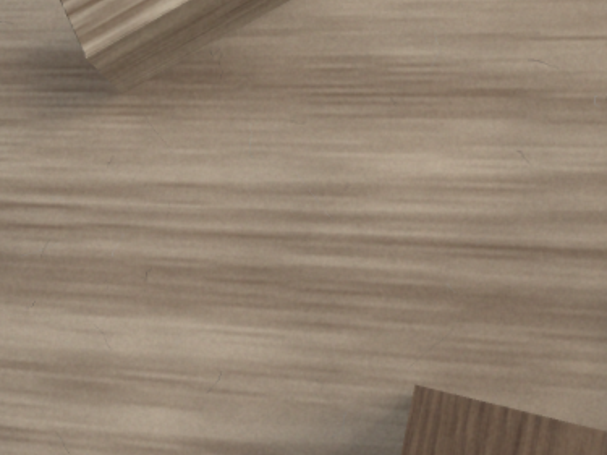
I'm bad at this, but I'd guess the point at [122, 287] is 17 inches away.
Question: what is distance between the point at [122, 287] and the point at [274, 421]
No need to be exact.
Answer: About 3 inches.

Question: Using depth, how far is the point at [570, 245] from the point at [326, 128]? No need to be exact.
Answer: About 4 inches.

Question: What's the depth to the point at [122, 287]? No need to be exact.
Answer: About 10 inches.

